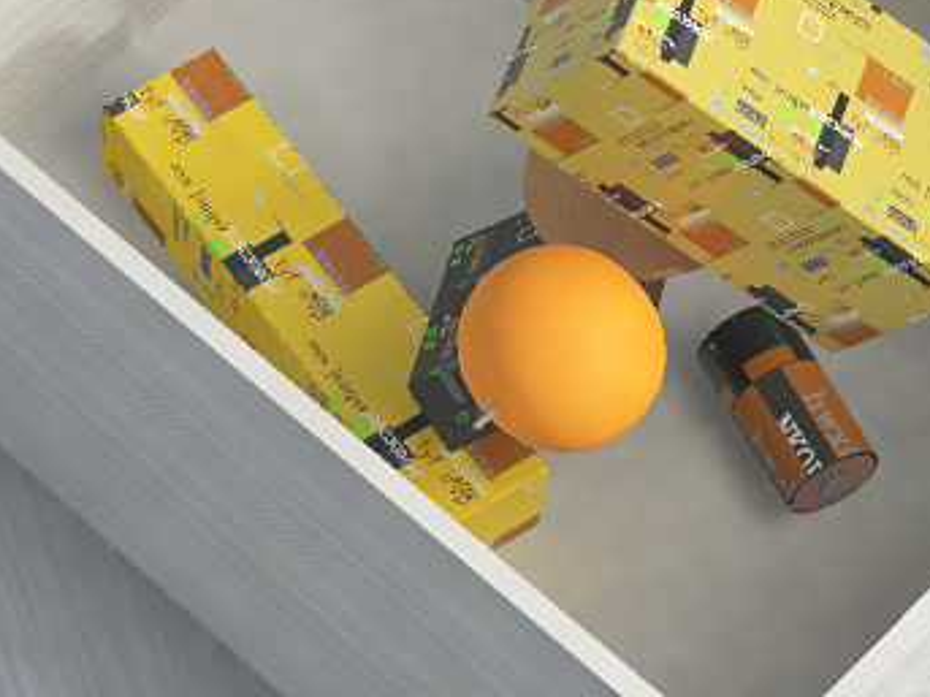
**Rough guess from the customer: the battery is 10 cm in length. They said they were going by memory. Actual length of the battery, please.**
approx. 7 cm

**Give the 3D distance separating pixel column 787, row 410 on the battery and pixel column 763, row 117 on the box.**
approx. 18 cm

